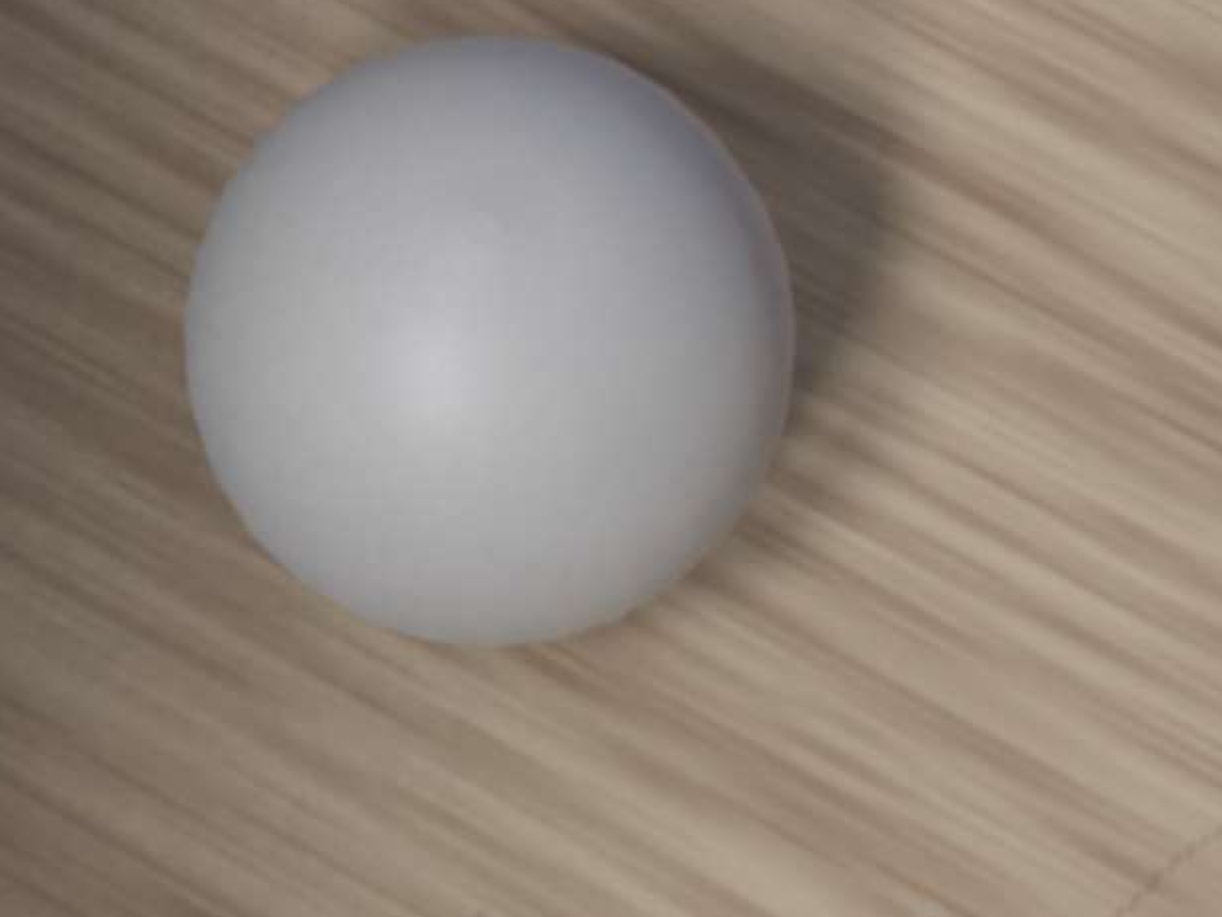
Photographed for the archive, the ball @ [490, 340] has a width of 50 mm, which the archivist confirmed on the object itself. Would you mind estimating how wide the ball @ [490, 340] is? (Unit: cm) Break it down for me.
Actual size = 5.0 cm (from the question)
Answer: 5.0 cm
